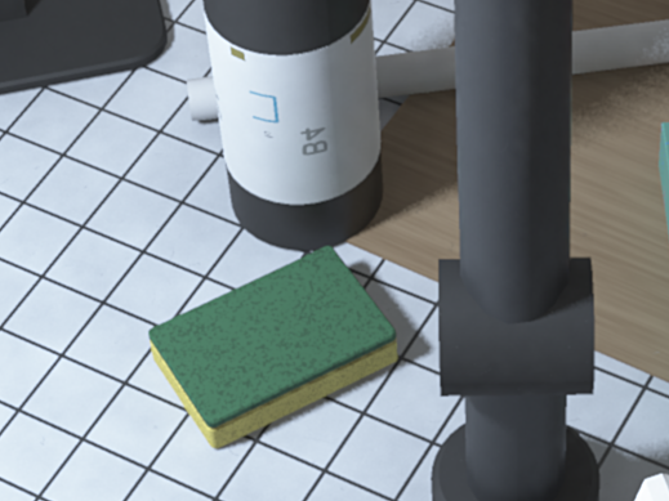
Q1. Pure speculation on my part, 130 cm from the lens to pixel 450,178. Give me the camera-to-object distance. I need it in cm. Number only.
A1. 132.8

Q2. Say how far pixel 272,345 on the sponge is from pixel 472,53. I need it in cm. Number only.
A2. 31.2

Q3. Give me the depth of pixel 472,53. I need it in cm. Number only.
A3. 96

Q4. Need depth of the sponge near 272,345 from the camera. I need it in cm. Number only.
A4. 122.8

